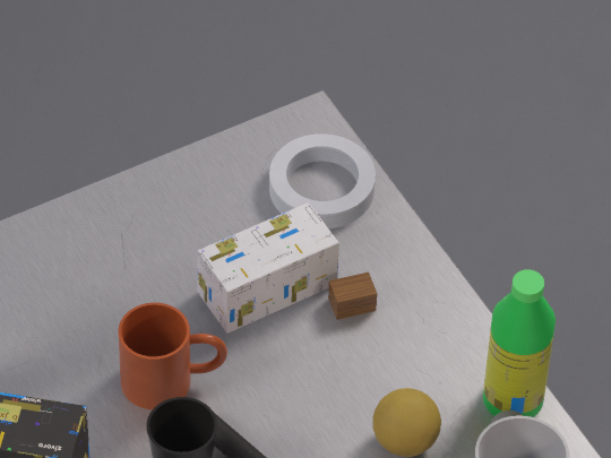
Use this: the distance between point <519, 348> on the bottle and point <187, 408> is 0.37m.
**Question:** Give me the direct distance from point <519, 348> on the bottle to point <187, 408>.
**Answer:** 0.37m.

